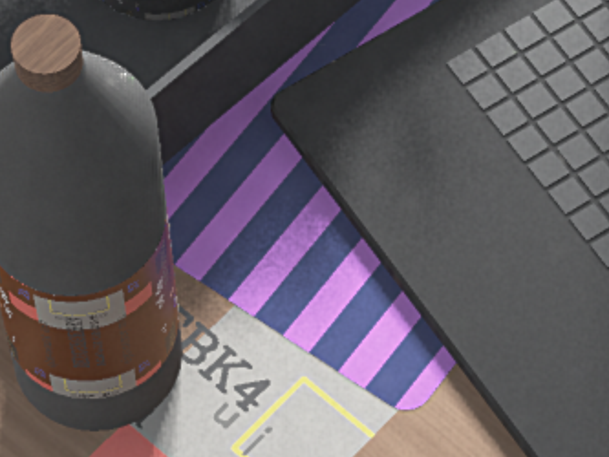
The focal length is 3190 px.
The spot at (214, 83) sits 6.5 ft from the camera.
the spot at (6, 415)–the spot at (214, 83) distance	0.8 ft
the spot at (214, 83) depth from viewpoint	6.5 ft
